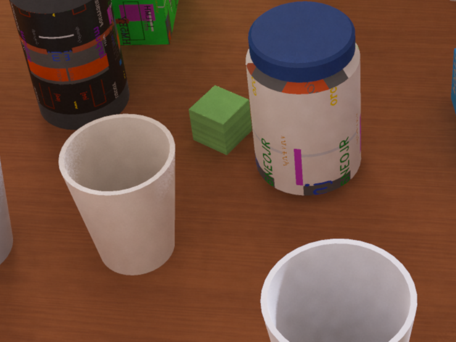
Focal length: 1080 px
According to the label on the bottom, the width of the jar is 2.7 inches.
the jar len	4.9 inches.
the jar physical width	2.7 inches.
